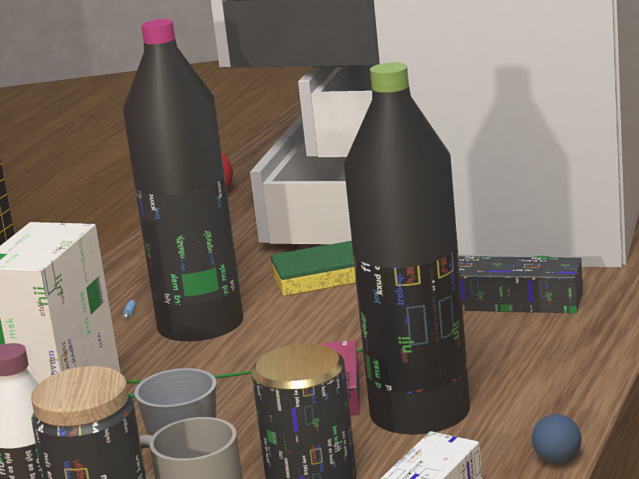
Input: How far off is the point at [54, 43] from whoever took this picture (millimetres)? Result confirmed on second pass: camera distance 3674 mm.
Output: 3674 mm
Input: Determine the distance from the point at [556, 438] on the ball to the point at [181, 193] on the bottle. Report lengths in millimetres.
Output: About 338 mm
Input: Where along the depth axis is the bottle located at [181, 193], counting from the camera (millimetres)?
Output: About 1137 mm
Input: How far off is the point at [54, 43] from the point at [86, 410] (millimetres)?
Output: About 2911 mm
